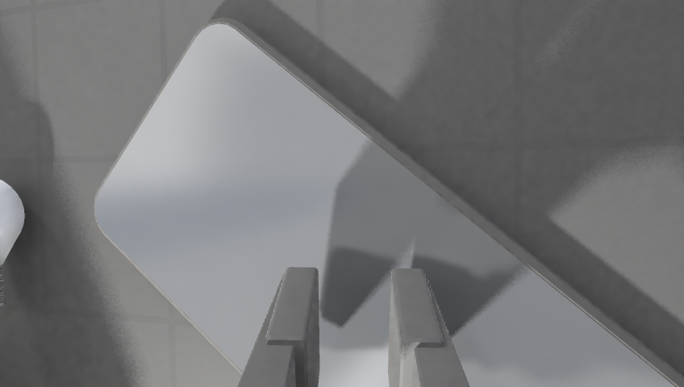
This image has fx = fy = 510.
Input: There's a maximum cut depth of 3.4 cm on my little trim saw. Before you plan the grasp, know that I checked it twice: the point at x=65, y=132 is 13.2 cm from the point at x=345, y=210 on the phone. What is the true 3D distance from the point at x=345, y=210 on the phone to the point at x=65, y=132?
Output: 13.2 cm
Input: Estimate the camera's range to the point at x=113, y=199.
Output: 19.5 cm
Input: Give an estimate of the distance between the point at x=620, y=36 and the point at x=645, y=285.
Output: 7.4 cm
